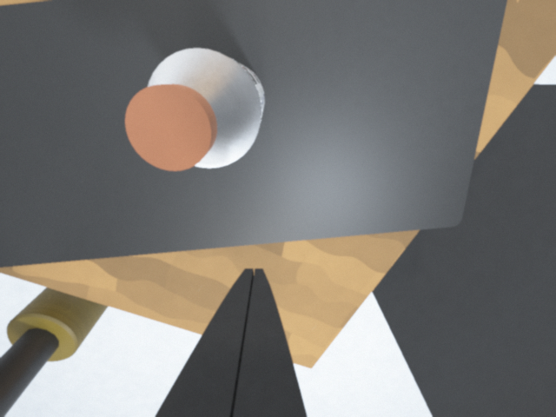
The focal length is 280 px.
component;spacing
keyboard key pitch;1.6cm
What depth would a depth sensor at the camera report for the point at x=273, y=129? Depth: 28.9cm.
